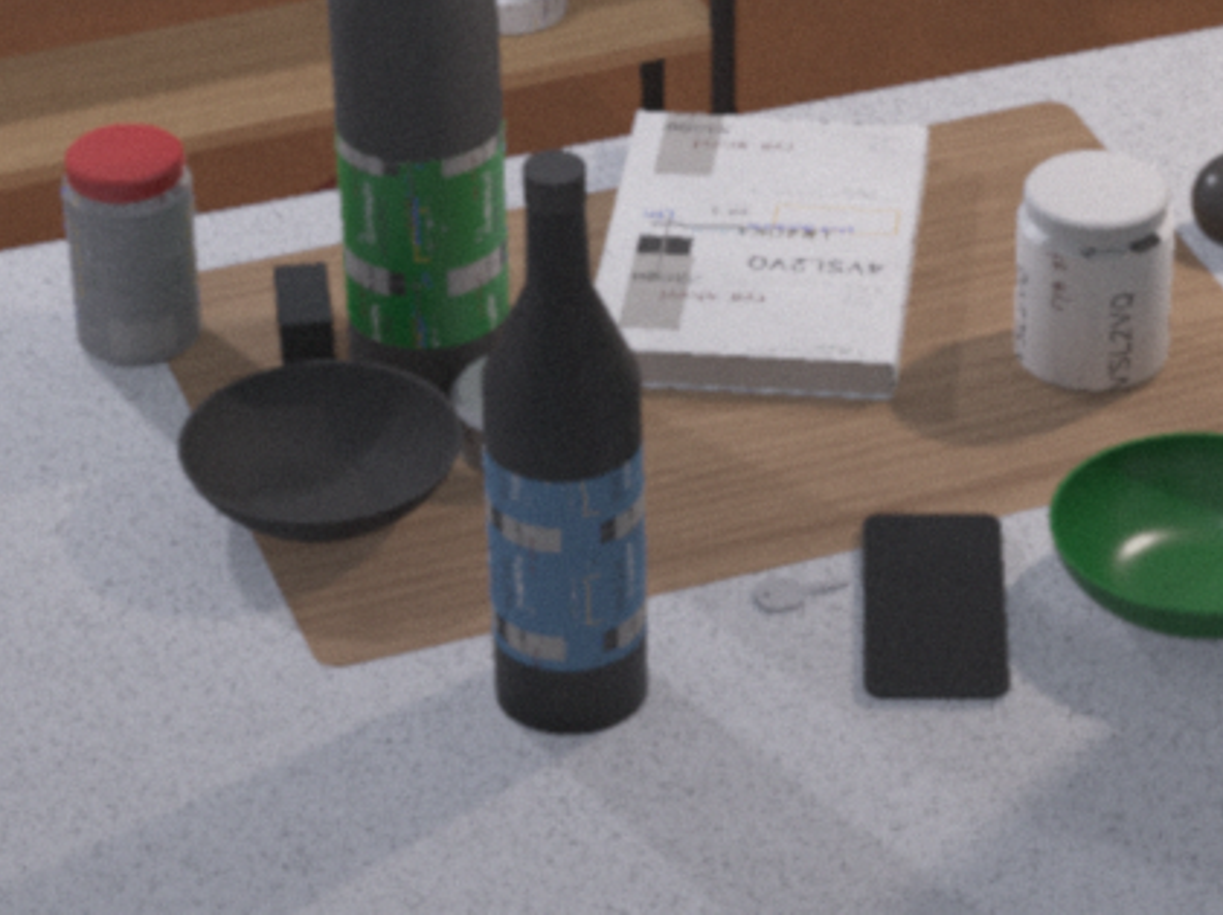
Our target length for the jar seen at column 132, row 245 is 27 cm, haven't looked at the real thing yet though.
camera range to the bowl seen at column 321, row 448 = 258 cm.
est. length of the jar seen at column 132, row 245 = 13 cm.
